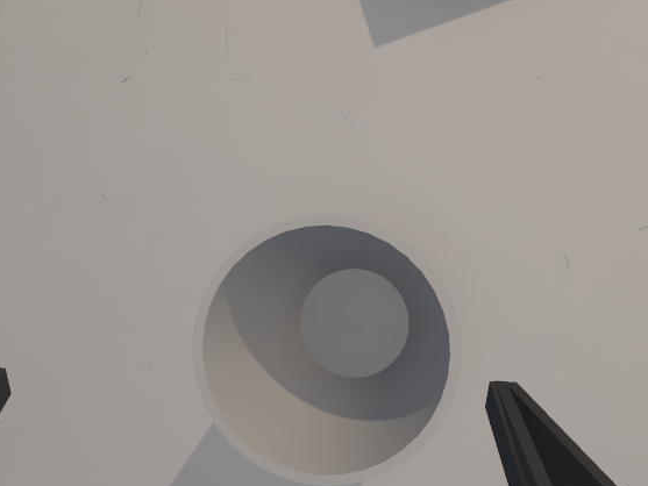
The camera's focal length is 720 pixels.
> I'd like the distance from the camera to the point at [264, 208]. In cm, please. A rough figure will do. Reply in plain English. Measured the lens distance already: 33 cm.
Using the given value, 33 cm.
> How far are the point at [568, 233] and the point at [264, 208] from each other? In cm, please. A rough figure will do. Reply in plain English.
I get 13 cm.
